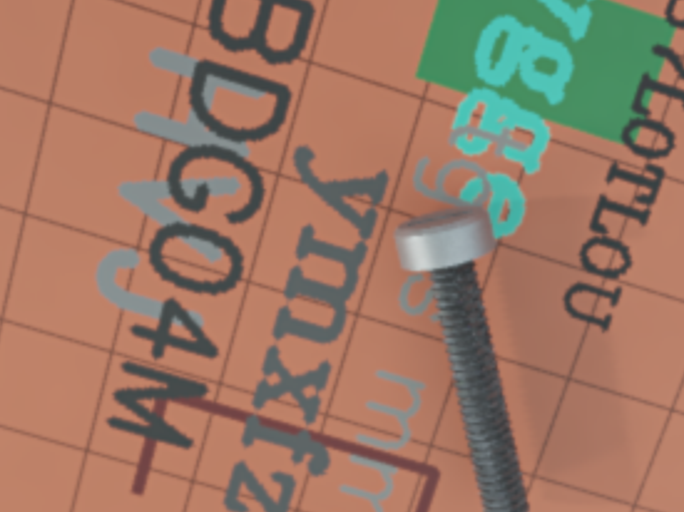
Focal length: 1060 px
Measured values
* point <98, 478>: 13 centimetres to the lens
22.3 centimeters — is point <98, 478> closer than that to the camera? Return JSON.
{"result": true}
